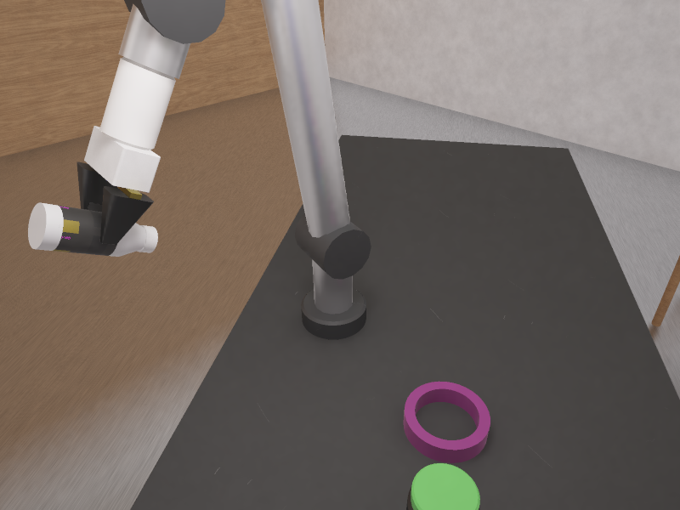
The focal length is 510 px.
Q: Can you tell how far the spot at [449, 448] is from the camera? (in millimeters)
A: 571 mm
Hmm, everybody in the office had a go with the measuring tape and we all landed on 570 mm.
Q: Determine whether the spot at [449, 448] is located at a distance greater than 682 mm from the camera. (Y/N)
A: N
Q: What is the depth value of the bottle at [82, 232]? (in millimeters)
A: 501 mm
